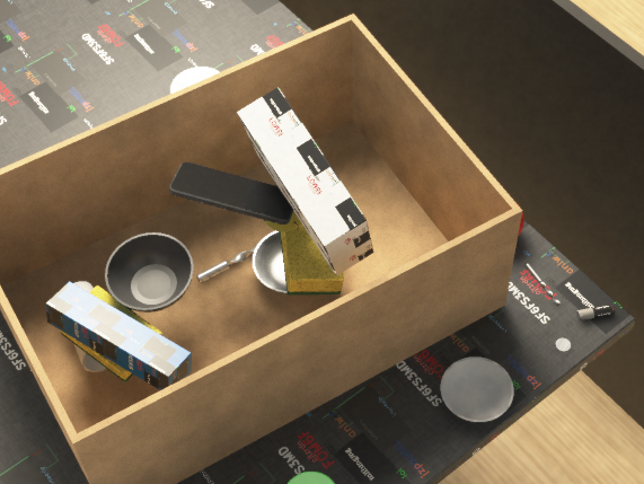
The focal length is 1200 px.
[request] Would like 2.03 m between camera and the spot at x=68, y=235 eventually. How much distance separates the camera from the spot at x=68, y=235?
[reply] 1.69 m.
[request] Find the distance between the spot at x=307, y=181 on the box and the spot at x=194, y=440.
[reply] 0.34 m.
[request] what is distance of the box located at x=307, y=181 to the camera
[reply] 1.43 m.
